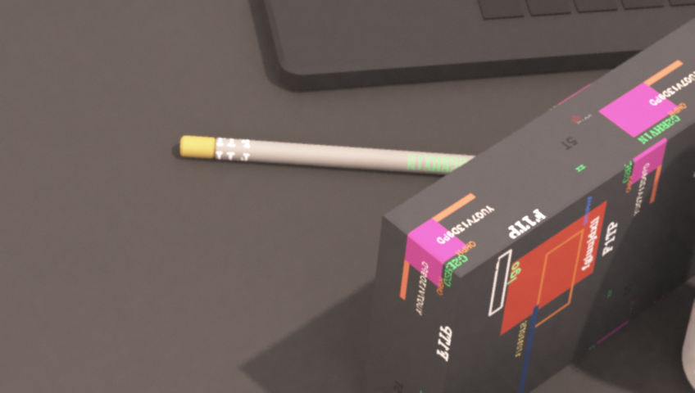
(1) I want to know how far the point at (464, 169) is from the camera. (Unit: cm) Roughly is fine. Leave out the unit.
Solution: 88
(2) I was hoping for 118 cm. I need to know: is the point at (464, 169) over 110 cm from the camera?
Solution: nope
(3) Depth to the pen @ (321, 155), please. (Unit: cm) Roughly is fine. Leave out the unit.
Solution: 100
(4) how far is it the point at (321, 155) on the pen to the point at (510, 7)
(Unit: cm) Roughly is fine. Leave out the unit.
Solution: 11
